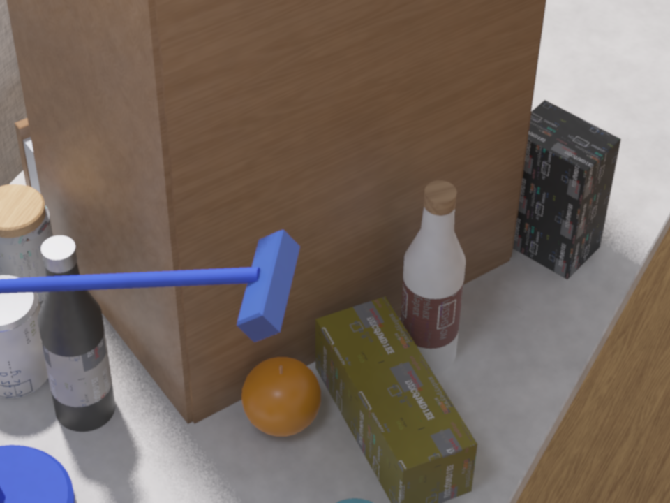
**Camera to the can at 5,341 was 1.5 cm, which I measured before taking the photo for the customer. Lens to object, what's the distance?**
Roughly 1.486 meters. The 1.5 cm figure must have the wrong number or unit.

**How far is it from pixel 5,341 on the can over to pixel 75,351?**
0.09 meters

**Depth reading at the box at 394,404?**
1.453 meters

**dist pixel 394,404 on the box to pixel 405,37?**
0.348 meters

